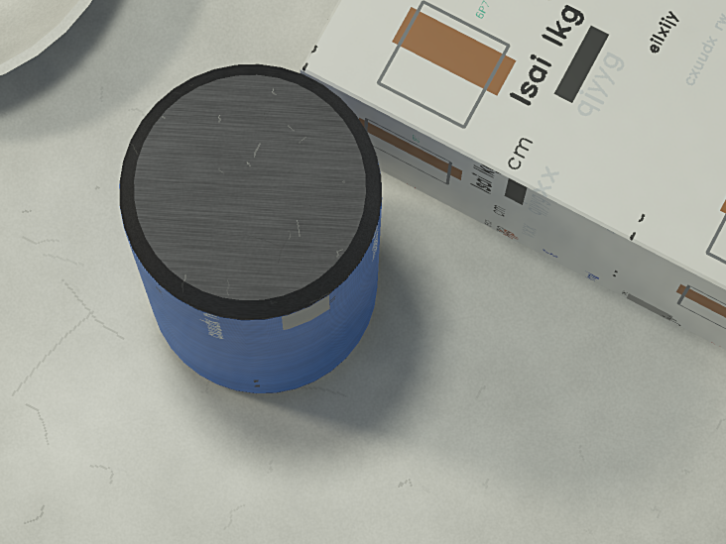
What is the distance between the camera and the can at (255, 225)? 70.7 cm
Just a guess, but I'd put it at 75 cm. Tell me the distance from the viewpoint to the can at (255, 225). 70.7 cm
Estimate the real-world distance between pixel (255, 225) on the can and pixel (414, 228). 13.2 cm
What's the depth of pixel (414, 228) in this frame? 83.2 cm
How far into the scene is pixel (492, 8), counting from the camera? 77.6 cm
